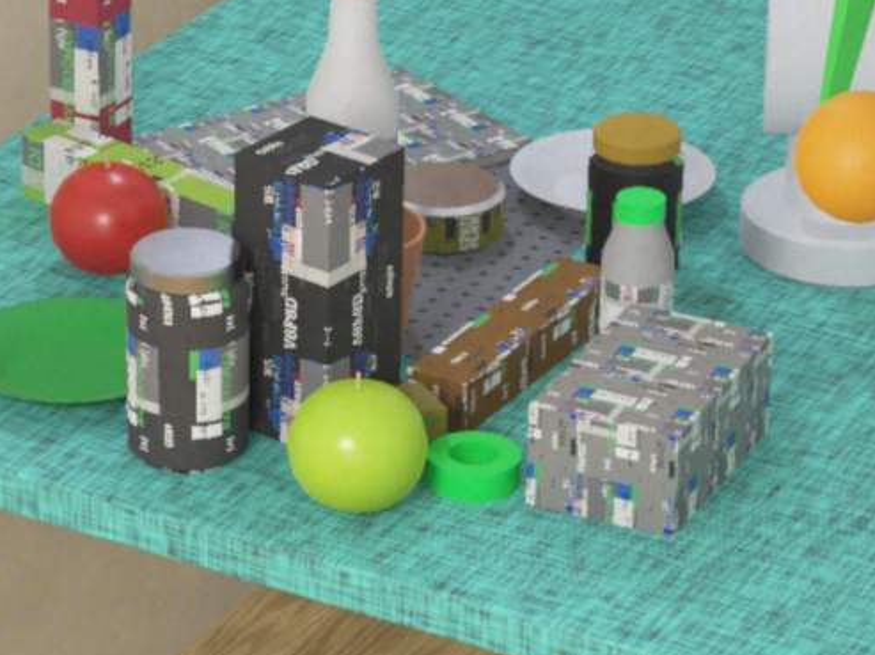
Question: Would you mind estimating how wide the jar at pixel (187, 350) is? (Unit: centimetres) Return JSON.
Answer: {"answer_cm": 7}

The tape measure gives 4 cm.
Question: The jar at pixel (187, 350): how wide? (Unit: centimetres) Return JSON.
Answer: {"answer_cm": 4}

